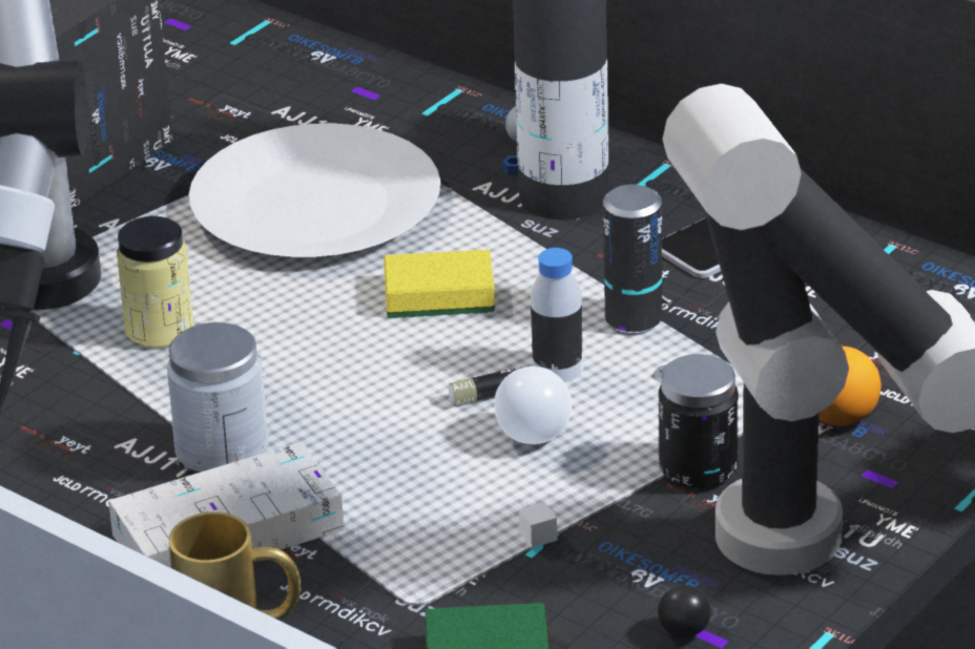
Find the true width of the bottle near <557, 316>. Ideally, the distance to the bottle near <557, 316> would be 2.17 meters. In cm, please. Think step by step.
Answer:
Distance ≈ 300.2 cm
Endpoints: (530, 315), (581, 314)
Span in the image = √((581 − 530)² + (315 − 314)²) = 51 px
Focal length ≈ 3370 px
True span = distance × span in the image ÷ focal length = 300.2 × 51 ÷ 3370 = 4.5 cm
